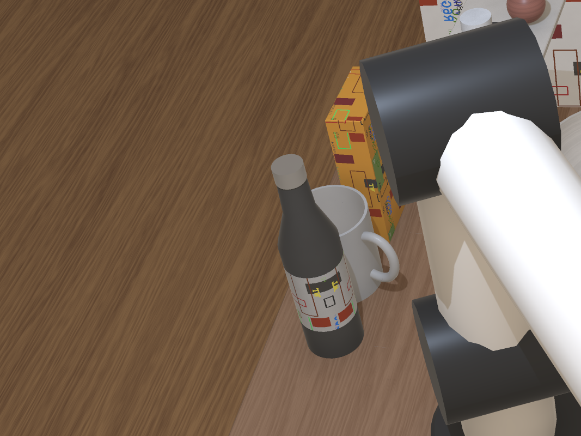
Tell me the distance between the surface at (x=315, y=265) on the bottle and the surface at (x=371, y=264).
13.5 cm
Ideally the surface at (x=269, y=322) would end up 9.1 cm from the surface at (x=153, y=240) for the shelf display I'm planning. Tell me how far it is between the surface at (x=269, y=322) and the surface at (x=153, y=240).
38.6 cm
